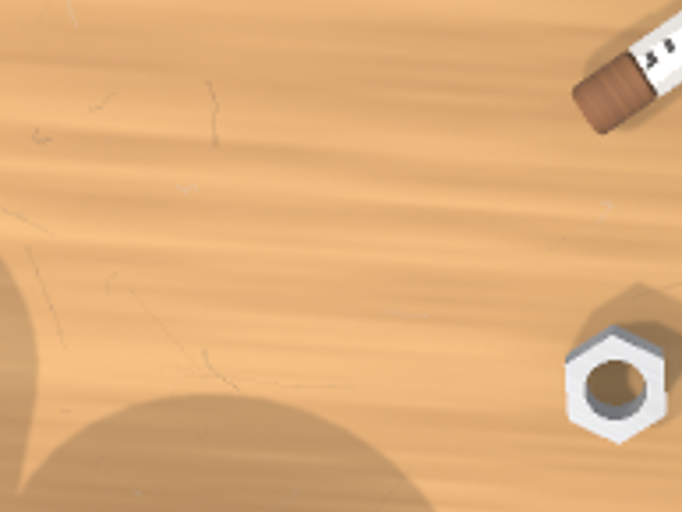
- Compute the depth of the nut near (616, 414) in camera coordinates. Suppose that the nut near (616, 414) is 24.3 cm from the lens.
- 24.3 cm
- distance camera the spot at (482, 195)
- about 25.2 cm
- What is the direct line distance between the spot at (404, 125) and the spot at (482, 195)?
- about 2.4 cm
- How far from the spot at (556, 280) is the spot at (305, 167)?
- about 6.5 cm
